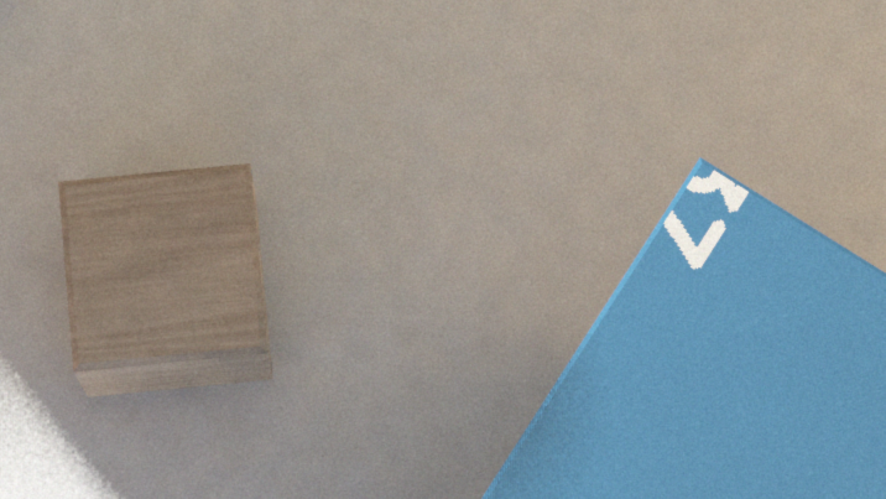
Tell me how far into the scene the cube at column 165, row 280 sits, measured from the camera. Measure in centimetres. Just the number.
68.4
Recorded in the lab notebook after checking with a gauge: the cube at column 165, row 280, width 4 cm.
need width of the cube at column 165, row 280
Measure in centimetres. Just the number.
4
